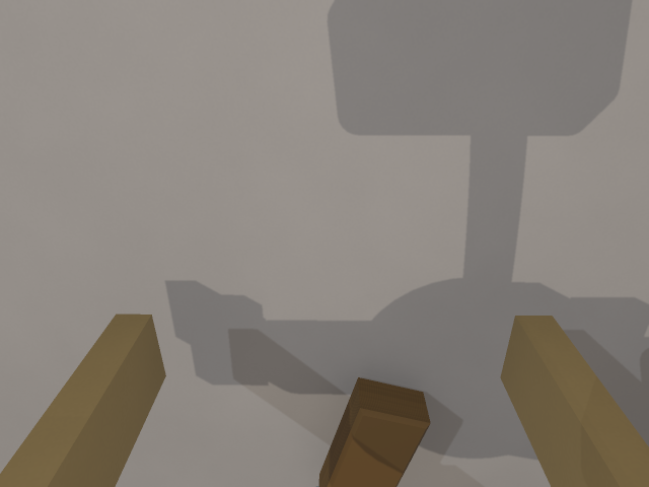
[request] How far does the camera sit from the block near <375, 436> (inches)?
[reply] approx. 6 in
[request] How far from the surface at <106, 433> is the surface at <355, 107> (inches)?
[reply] approx. 4 in
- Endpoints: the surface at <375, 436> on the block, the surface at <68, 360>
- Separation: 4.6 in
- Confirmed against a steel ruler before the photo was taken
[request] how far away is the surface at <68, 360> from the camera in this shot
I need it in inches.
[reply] approx. 6.4 in
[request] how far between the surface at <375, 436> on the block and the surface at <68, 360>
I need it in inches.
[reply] 4.6 in
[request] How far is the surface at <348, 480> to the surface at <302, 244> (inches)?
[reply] approx. 3.7 in
